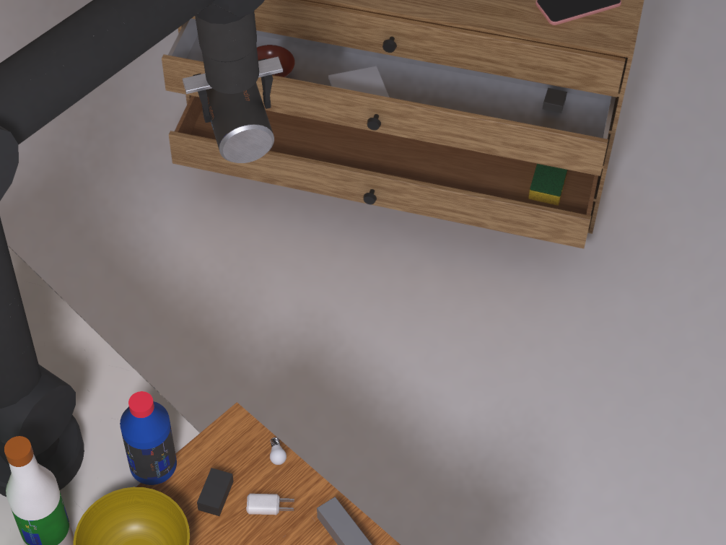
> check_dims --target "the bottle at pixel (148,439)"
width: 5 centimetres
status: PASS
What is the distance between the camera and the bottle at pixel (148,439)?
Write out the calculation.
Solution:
Physical span = 5.0 cm (as stated)
Endpoints: (123, 442), (172, 433)
Span in the image = √((172 - 123)² + (442 - 433)²) = 50 px
Focal length ≈ 1380 px
Distance from the camera = focal length × physical span / span in the image = 1380 × 5.0 / 50 = 138.0 cm
